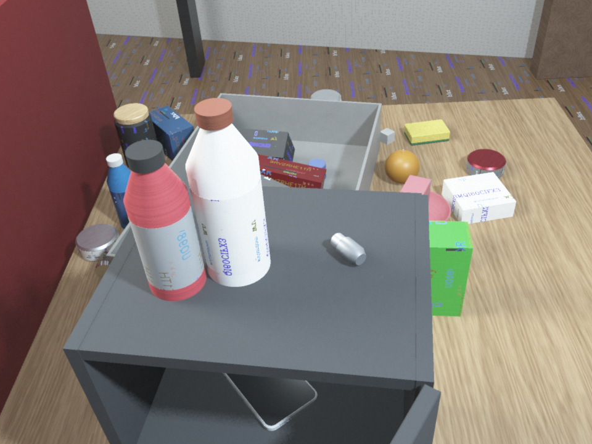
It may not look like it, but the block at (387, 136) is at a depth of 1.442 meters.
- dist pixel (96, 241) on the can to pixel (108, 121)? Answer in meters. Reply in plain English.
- It comes to 0.505 meters.
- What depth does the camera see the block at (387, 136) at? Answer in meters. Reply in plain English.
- No need to estimate: it's 1.442 meters.
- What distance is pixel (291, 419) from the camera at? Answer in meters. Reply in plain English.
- 0.659 meters.
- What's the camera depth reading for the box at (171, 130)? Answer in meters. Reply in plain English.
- The depth is 1.408 meters.
